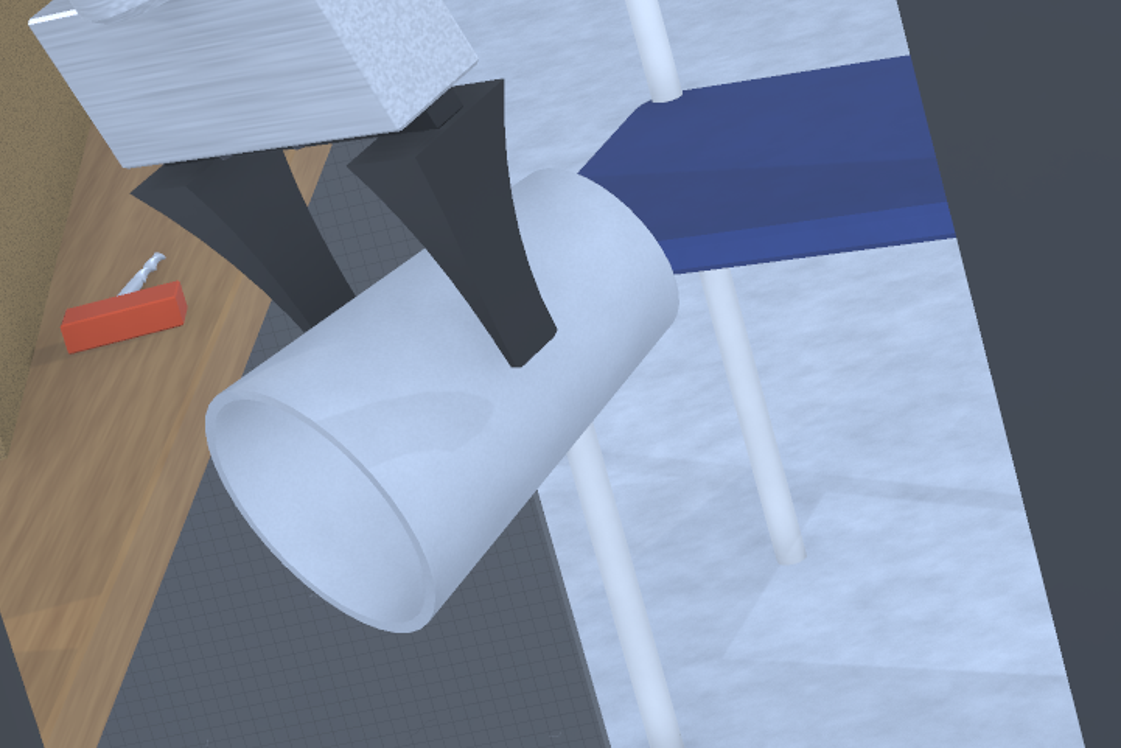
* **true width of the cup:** 6cm
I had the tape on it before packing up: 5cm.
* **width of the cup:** 5cm
